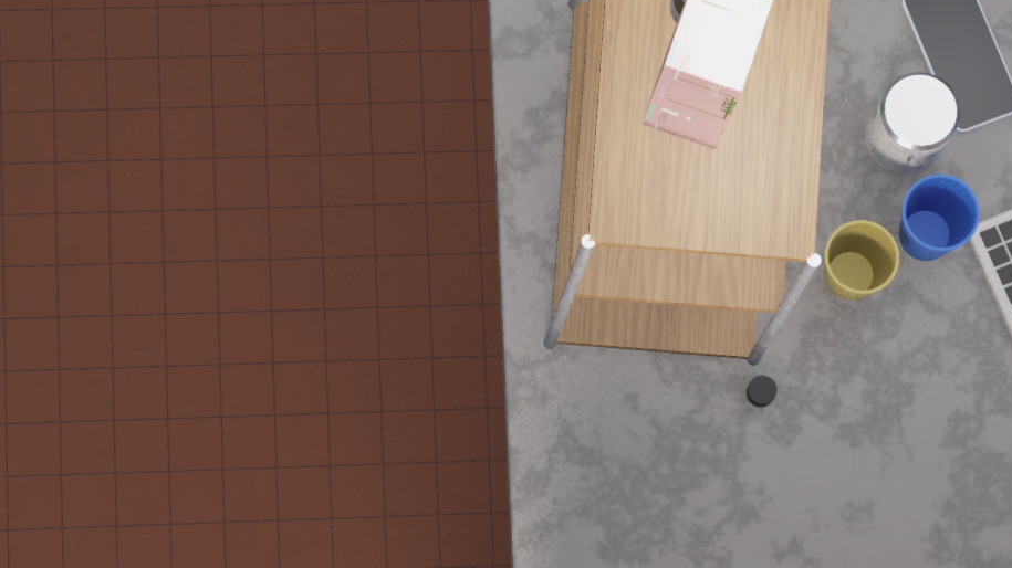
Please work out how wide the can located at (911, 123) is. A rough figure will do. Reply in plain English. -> I'd put it at 7 cm.
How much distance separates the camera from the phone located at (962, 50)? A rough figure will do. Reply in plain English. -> Around 438 cm.
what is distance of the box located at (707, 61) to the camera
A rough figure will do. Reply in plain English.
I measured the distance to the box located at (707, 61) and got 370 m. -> About 370 cm, going by the photo. Is 370 m a typo?
